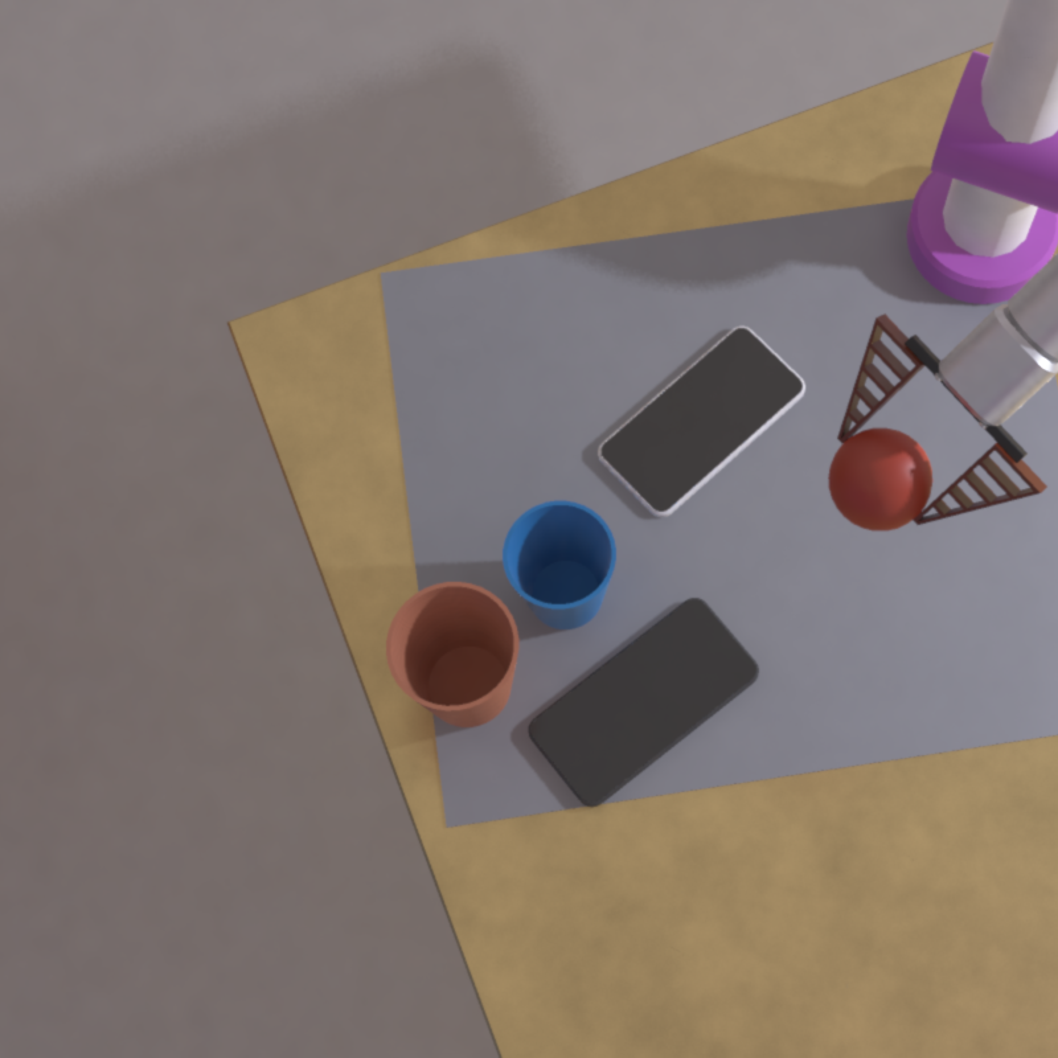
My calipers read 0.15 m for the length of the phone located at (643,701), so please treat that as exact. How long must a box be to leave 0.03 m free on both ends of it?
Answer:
0.21 m
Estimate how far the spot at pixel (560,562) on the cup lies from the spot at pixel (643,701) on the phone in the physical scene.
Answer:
About 0.11 m
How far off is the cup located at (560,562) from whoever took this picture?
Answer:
About 1.34 m
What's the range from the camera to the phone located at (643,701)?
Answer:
About 1.3 m
